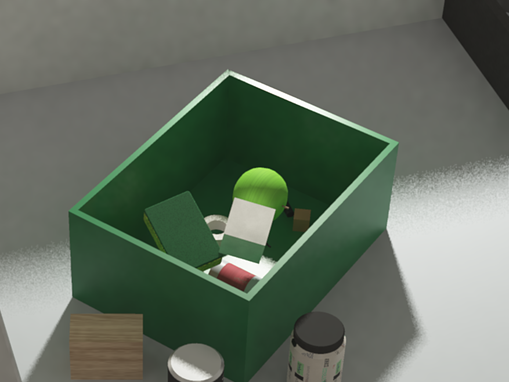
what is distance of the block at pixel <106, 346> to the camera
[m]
2.16 m
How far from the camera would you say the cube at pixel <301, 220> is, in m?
2.4 m
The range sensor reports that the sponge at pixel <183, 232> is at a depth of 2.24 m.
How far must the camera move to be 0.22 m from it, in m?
2.02 m
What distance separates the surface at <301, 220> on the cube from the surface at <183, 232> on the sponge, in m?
0.25 m
